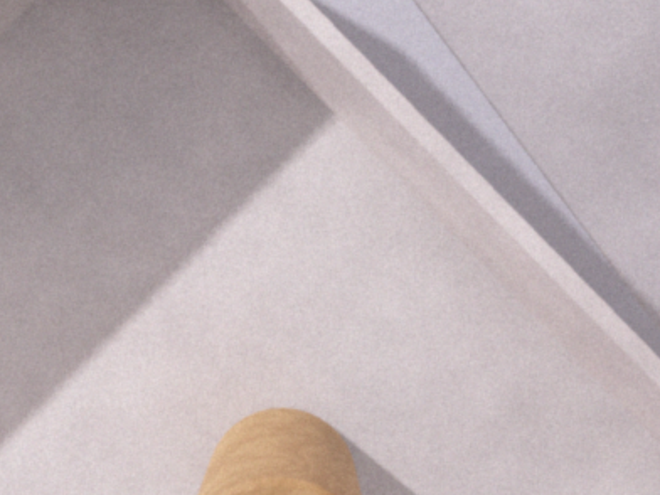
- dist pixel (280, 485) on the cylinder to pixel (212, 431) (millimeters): 61
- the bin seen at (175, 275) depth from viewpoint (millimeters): 205
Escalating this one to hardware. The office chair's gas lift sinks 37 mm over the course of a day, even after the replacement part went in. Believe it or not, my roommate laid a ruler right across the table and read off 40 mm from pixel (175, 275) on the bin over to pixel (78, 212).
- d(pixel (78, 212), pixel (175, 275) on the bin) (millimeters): 40
